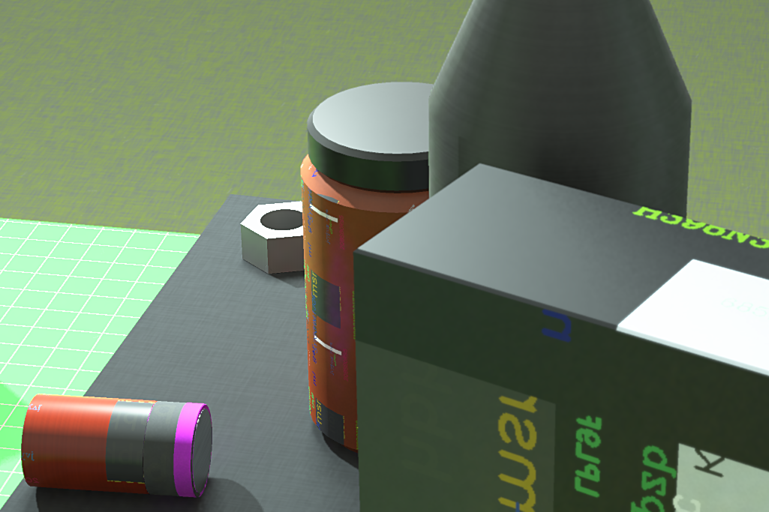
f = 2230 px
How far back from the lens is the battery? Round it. Approx. 0.77 m.
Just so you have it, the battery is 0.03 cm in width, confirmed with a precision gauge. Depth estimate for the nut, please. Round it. Approx. 0.93 m.
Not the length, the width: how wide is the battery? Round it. Roughly 0.03 m. The 0.03 cm figure must have the wrong number or unit.
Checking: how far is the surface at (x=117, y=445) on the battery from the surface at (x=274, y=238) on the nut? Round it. Approx. 0.18 m.
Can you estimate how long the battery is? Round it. Approx. 0.07 m.
